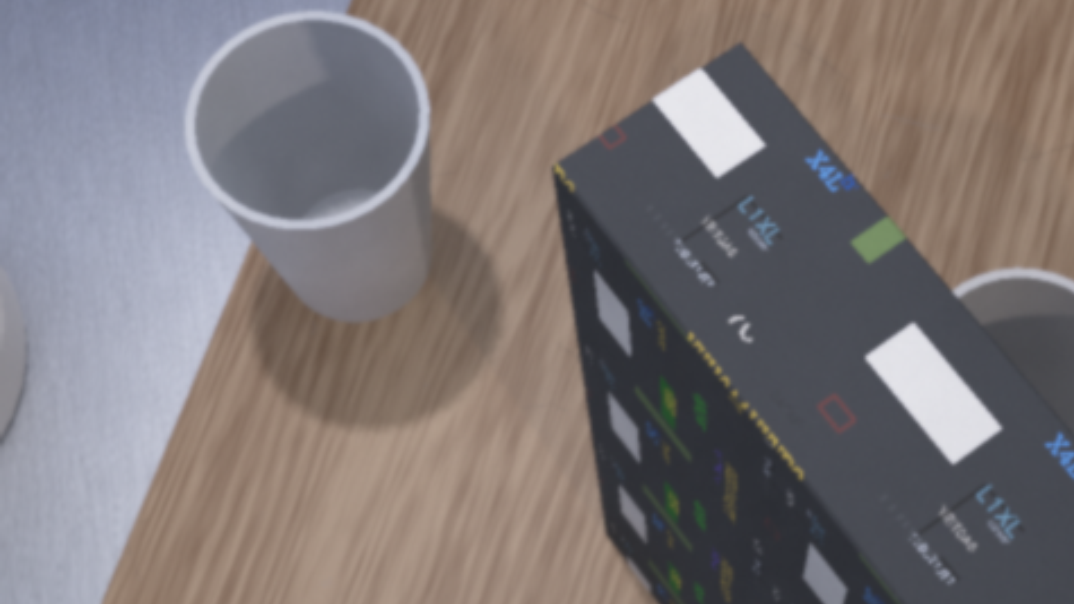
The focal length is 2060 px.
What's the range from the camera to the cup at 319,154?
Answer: Approximately 764 mm.
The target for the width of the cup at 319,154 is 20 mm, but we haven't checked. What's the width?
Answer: Approximately 76 mm.
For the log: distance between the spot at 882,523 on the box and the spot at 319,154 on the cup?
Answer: Approximately 392 mm.
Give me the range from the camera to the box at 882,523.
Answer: Approximately 439 mm.
